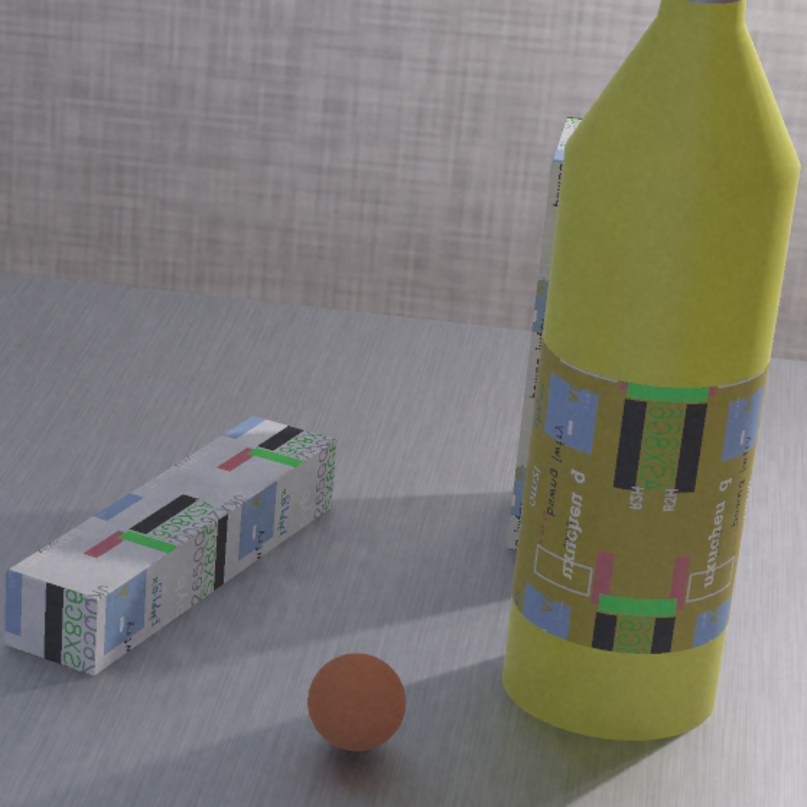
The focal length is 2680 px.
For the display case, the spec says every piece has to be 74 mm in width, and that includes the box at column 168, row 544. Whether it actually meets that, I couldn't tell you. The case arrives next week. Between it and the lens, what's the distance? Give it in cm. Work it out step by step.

Actual size ≈ 5.7 cm
Opposite edges: (137, 490), (204, 596)
Size in the image = √((204 - 137)² + (596 - 490)²) = 125 px
Distance from the camera = focal length · actual size / size in the image = 2680 · 5.7 / 125 = 122.2 cm
